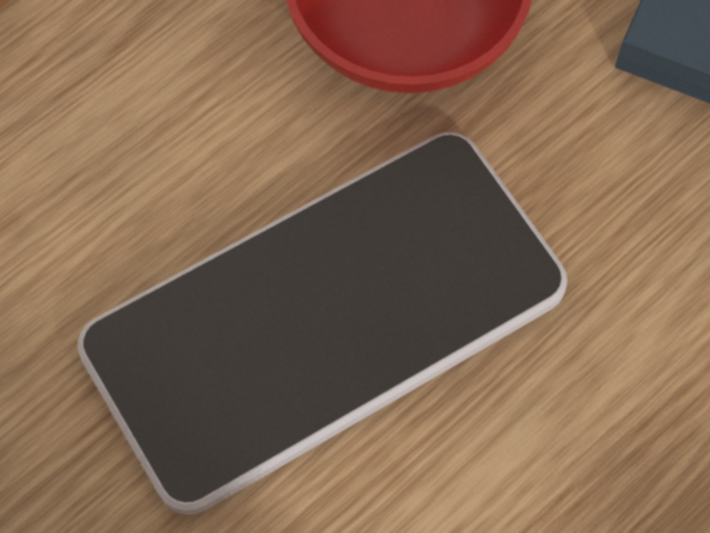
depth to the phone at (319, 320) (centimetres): 50
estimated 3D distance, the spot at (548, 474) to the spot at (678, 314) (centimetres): 7
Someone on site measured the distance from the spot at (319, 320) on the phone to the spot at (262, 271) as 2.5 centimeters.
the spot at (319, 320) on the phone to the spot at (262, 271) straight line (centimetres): 2.5
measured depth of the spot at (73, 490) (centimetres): 48.9
